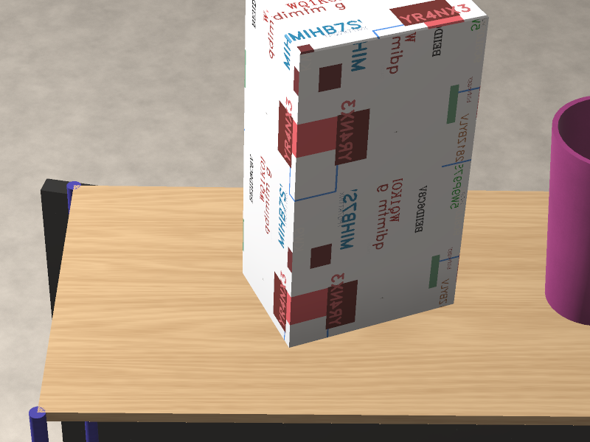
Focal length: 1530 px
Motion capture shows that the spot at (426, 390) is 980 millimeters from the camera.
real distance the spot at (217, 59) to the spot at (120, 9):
368 millimeters.
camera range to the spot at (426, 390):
980 millimeters.
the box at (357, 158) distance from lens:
933 millimeters.
